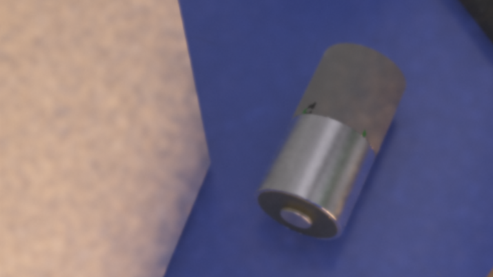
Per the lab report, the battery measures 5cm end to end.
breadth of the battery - 2.3cm
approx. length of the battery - 5cm
